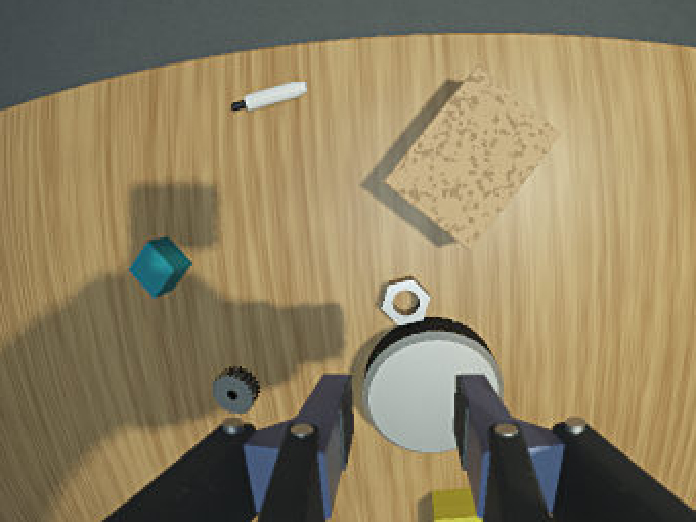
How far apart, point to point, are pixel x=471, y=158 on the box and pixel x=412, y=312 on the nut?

10.1 centimetres

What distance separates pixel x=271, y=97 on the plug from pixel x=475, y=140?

12.6 centimetres

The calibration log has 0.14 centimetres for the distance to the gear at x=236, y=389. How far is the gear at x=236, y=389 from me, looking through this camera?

It looks closer to 27.8 centimetres, so I'd double-check that 0.14 centimetres.

